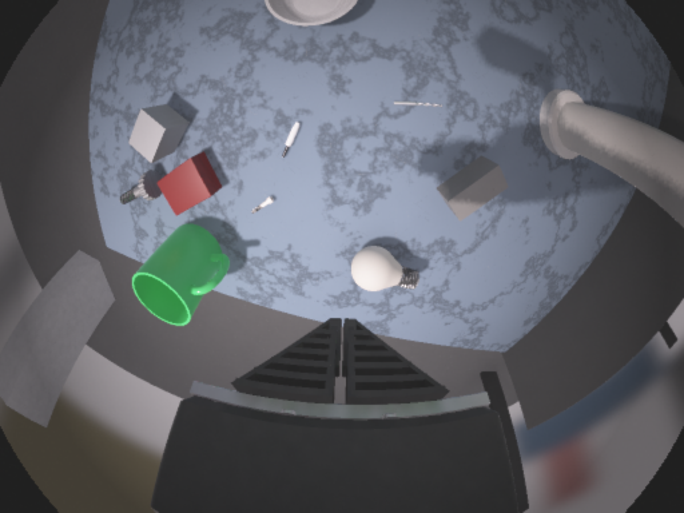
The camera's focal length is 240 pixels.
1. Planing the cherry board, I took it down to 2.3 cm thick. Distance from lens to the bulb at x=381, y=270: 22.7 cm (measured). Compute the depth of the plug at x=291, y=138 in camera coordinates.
roughly 18.9 cm
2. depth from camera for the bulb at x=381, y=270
22.7 cm
